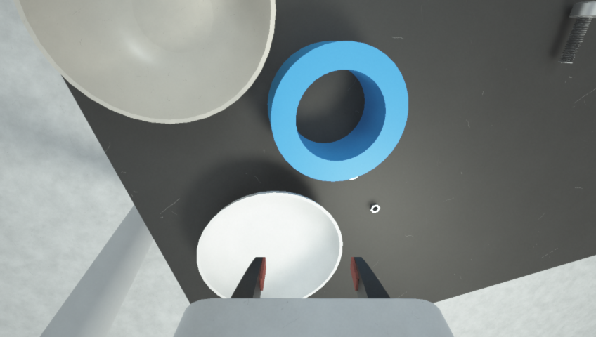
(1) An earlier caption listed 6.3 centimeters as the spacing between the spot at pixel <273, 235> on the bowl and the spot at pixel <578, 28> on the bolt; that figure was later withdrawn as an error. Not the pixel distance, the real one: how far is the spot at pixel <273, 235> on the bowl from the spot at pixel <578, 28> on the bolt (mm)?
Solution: About 364 millimeters, straight-line.
